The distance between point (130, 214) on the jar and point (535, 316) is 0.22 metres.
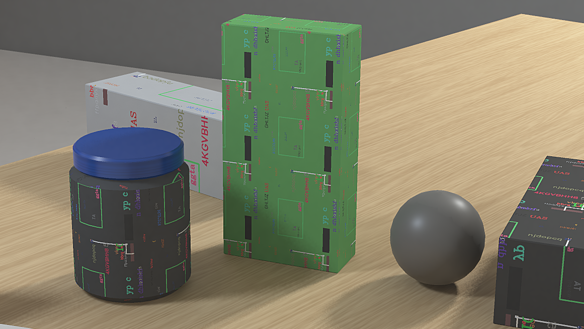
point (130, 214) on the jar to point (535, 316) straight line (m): 0.22
